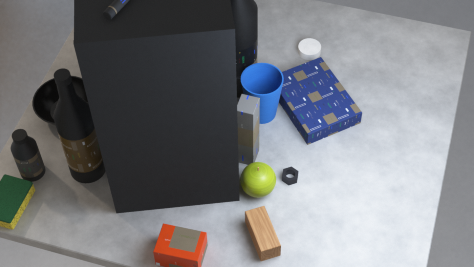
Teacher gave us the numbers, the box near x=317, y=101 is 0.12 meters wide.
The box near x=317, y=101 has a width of 0.12 meters.
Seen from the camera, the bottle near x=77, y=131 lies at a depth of 1.36 meters.
